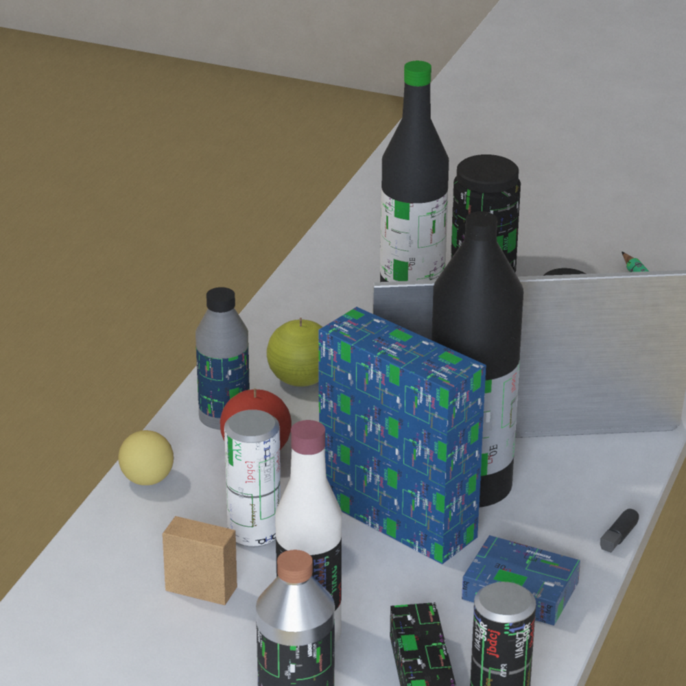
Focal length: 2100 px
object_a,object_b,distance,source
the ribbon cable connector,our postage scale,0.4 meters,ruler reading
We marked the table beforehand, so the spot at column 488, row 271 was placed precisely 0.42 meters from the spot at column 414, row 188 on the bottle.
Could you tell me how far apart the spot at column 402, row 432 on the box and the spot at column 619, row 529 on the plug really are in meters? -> 0.28
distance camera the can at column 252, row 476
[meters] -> 2.33
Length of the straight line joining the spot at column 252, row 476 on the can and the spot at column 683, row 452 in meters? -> 0.57
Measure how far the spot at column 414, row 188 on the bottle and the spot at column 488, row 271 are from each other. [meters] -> 0.42
